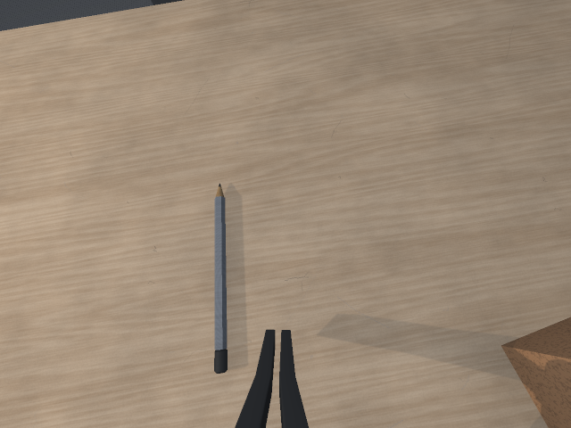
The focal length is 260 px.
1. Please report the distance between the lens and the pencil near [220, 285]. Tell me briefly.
That's 16.7 cm.
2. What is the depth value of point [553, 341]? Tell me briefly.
Somewhere near 13.5 cm.
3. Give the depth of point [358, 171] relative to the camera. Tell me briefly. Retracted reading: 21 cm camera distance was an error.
About 19.7 cm.
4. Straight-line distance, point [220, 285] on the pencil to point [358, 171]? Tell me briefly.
Approximately 12.8 cm.
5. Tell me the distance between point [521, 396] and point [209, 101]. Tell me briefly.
Around 29.4 cm.
